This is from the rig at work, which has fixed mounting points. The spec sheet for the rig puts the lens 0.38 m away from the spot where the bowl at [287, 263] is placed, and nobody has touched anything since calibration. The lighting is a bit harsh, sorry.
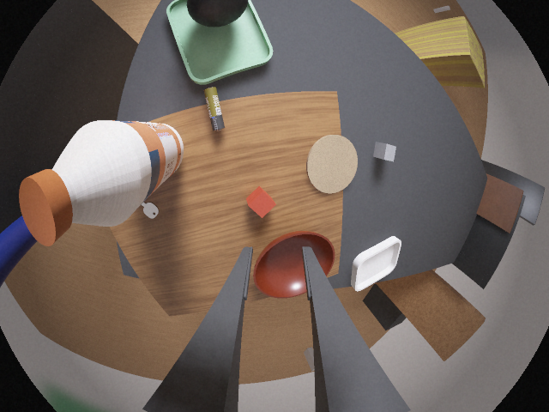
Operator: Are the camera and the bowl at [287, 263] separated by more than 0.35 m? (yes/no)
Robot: Yes
